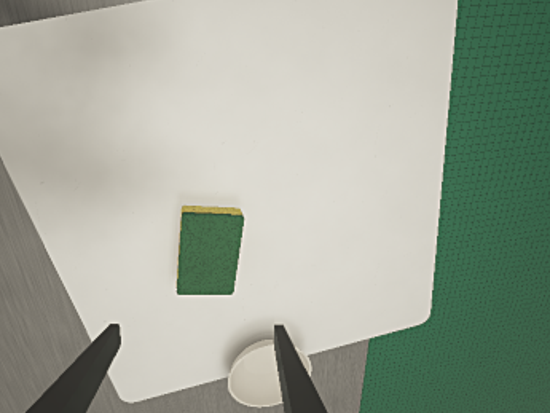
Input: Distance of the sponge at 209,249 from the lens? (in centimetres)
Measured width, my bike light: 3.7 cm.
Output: 34.3
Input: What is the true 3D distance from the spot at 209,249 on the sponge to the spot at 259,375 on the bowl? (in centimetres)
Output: 23.2
